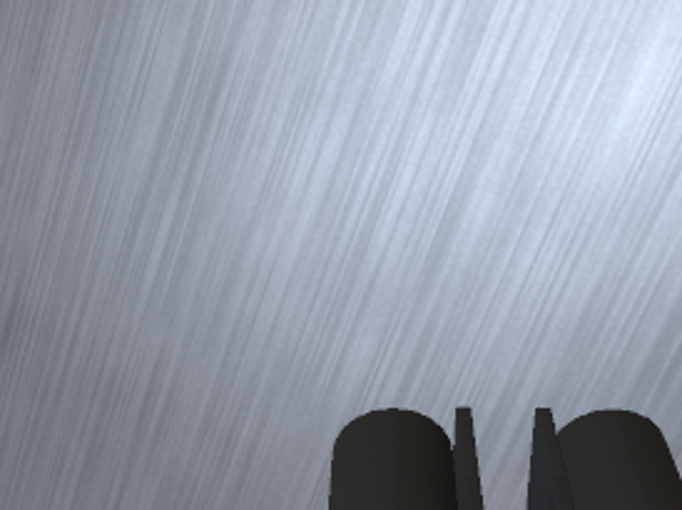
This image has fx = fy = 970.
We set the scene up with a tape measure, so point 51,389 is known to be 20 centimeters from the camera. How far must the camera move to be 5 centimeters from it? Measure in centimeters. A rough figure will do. 15
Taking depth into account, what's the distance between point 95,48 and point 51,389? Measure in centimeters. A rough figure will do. 7
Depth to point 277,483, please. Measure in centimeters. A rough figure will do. 18
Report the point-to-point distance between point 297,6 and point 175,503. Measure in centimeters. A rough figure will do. 10
